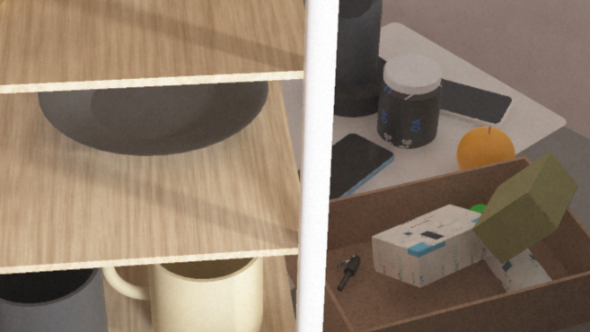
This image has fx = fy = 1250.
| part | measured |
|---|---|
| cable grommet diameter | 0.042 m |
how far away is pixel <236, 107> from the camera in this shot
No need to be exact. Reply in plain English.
The distance from the camera to pixel <236, 107> is 0.9 m.
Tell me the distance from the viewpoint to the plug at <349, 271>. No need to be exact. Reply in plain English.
Along the camera's viewing axis, the plug at <349, 271> is 1.36 m out.
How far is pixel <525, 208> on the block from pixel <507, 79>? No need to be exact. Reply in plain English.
A straight line from pixel <525, 208> on the block to pixel <507, 79> would be 0.68 m long.
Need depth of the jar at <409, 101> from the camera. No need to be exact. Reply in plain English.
In camera coordinates, the jar at <409, 101> has a depth of 1.52 m.
